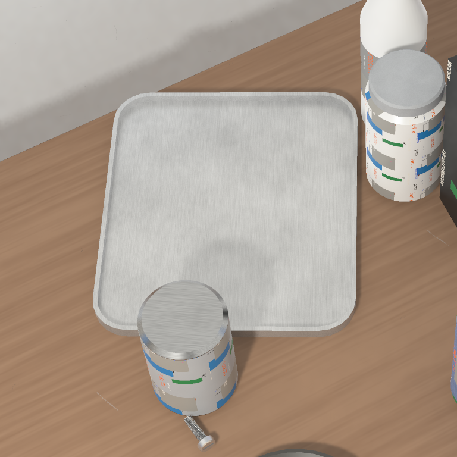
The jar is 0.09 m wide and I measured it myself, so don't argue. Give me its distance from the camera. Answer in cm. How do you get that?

Physical size = 9.0 cm (from the question)
Edges: (365, 125), (443, 125)
Apparent size = 443 - 365 = 78 px
Focal length ≈ 1540 px
Distance = focal length * physical size / apparent size = 1540 * 9.0 / 78 = 177.7 cm
